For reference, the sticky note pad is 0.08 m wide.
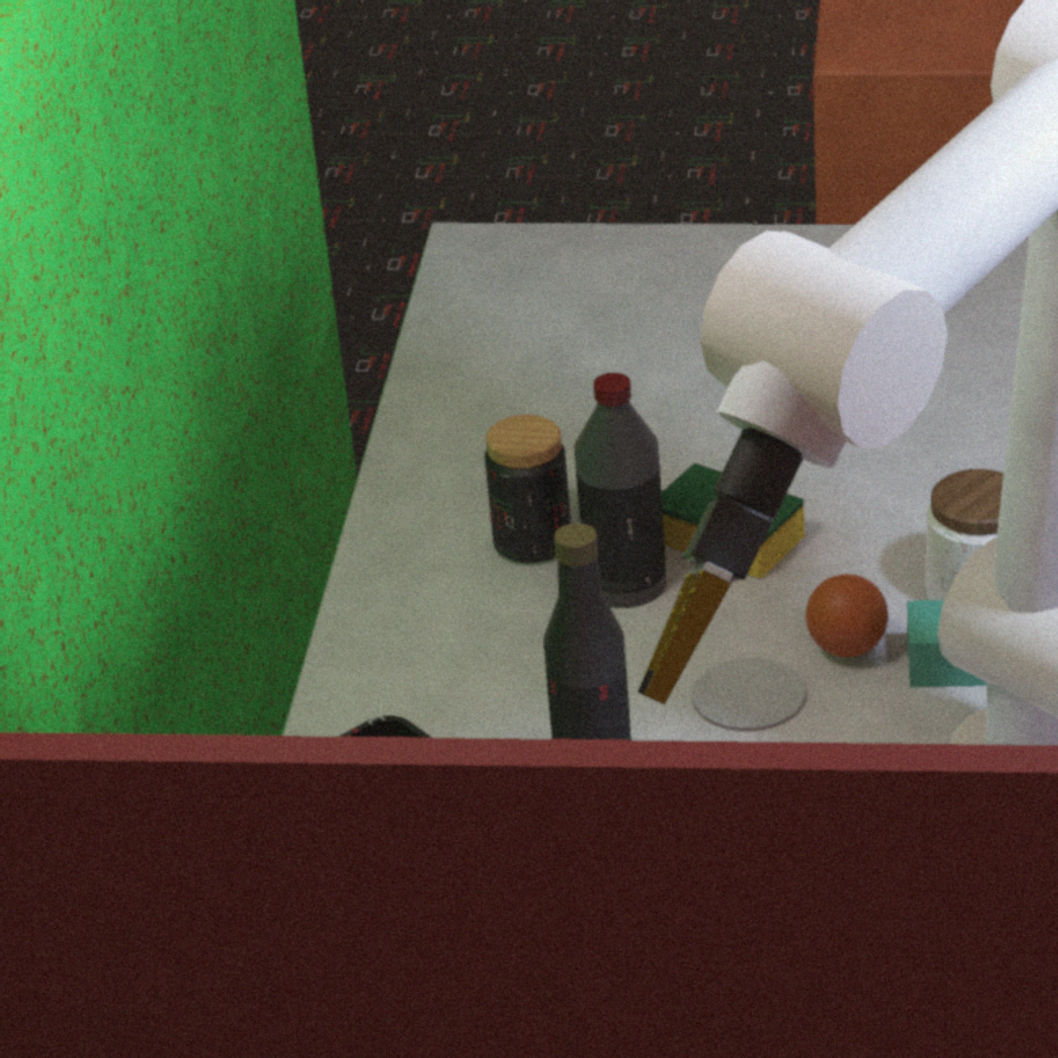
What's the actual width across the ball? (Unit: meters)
0.06 m
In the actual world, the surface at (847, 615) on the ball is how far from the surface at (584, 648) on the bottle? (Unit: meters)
0.27 m
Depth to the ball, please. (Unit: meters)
2.38 m
